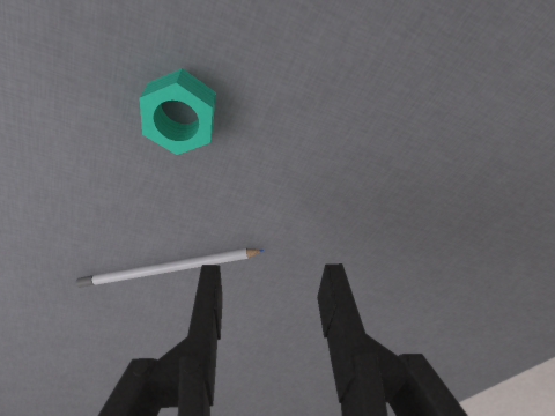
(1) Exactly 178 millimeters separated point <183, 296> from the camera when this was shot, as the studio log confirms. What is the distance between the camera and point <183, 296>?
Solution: 178 millimeters
